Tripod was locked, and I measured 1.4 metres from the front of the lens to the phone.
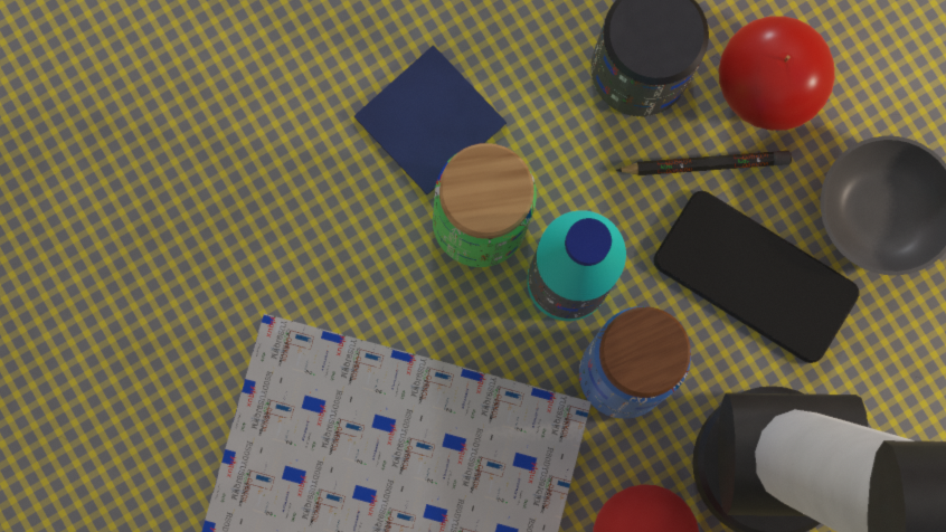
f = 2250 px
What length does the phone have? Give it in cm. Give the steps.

Distance: about 140.0 cm (given)
Opposite edges: (673, 224), (839, 328)
Size in the image = sqrt((839 - 673)^2 + (328 - 224)^2) = 196 px
Real size = distance * size in the image / focal length = 140.0 * 196 / 2250 = 12.2 cm
